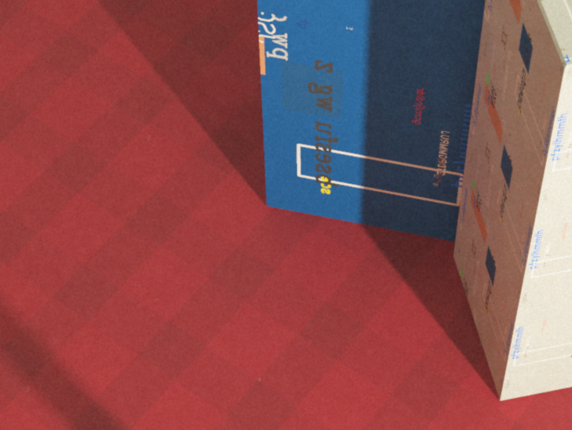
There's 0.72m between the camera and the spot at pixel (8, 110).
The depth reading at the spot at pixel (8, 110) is 0.72m.
